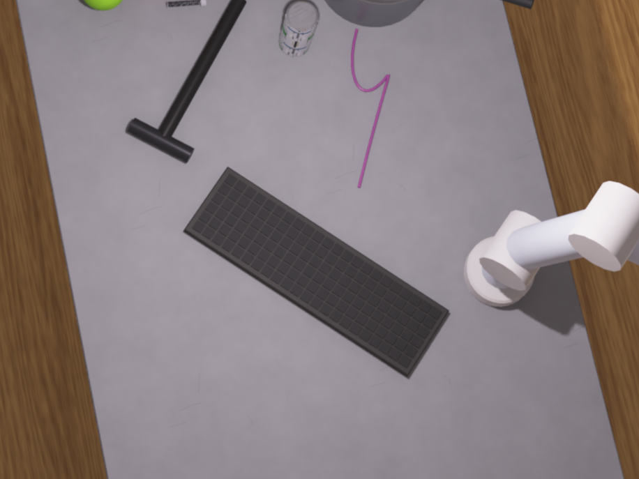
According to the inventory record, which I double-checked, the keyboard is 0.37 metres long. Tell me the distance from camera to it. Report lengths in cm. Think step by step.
Actual size ≈ 37.0 cm, as given
Opposite edges: (205, 198), (427, 343)
Apparent size = √((427 - 205)² + (343 - 198)²) = 265 px
Focal length ≈ 1920 px
Depth = focal length · actual size / apparent size = 1920 · 37.0 / 265 = 268.1 cm
